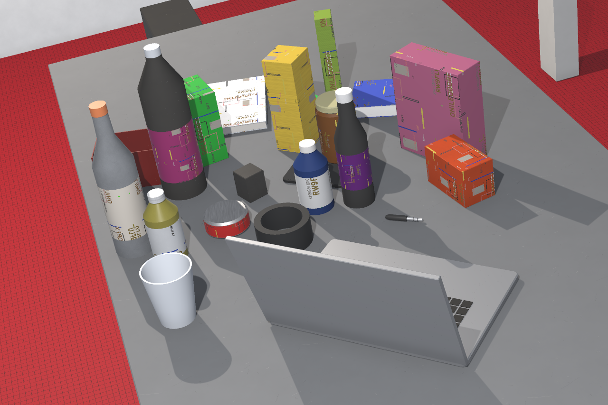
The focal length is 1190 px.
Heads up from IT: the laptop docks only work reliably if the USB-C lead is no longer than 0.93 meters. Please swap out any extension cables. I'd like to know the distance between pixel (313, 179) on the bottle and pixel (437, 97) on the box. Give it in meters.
About 0.28 meters

